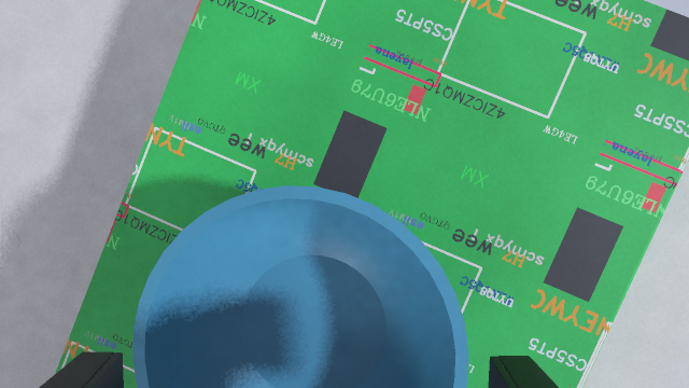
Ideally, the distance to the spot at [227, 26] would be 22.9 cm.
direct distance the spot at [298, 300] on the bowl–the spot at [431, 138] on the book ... 5.7 cm
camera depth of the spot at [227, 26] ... 17.2 cm
